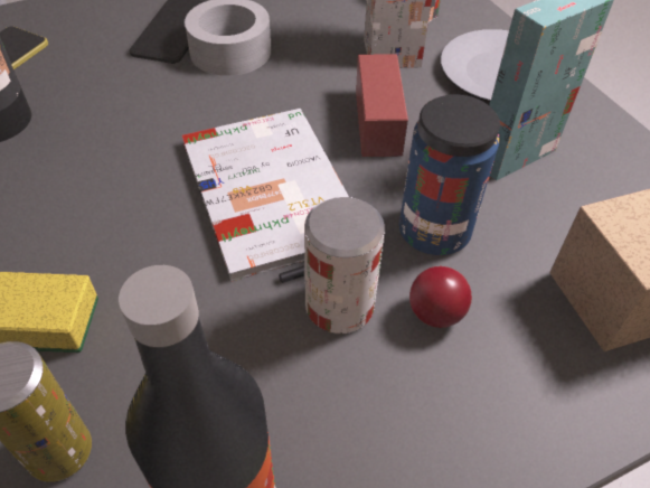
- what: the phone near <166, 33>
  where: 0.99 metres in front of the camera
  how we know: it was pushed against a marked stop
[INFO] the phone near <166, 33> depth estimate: 0.99 metres
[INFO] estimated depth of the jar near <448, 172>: 0.62 metres
